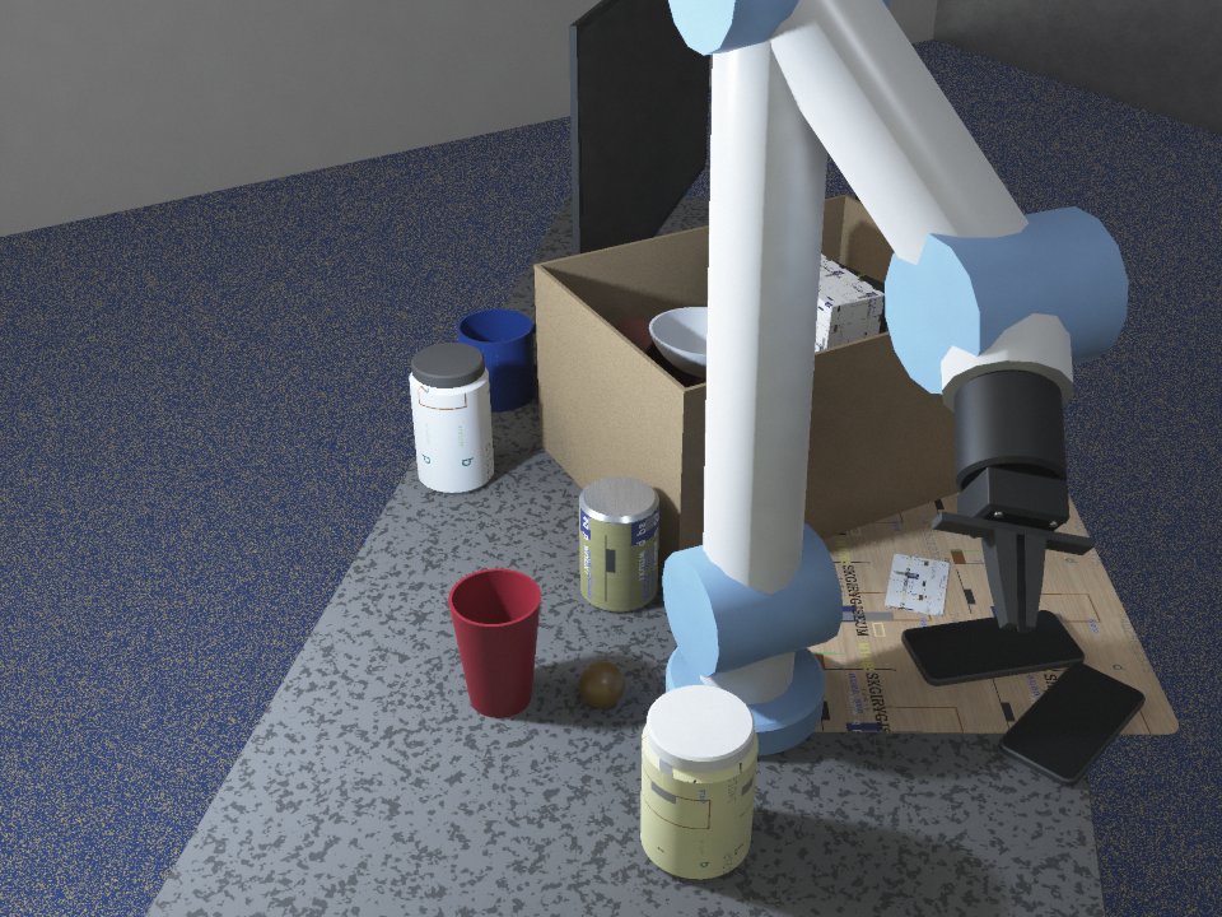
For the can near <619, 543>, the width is 7.1 centimeters.
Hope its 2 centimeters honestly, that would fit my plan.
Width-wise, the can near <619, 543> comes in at 7.1 centimeters.
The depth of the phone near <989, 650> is 121.9 centimeters.
